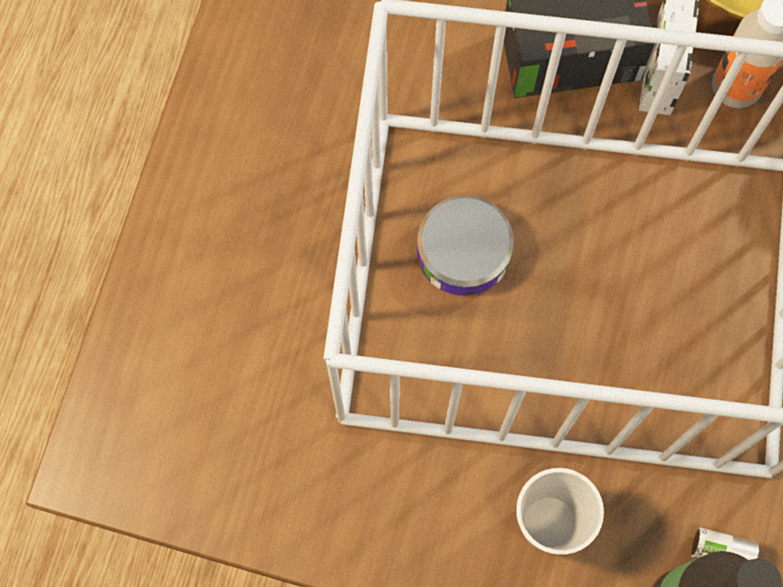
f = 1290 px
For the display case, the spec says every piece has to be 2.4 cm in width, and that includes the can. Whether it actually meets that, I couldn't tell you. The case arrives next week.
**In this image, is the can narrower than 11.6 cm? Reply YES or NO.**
YES

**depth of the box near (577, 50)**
113.7 cm

